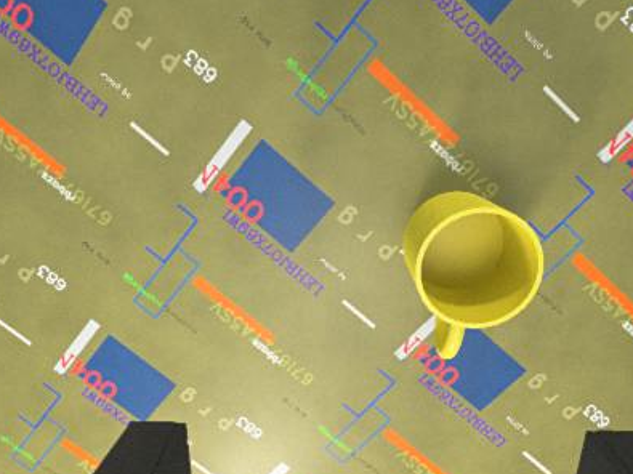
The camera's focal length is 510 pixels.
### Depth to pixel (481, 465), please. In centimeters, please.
43.3 centimetres.

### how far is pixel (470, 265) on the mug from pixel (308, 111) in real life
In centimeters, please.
16.8 centimetres.

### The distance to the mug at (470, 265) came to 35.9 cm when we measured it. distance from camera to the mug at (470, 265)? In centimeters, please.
35.9 centimetres.

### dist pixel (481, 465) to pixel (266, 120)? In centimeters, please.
31.5 centimetres.

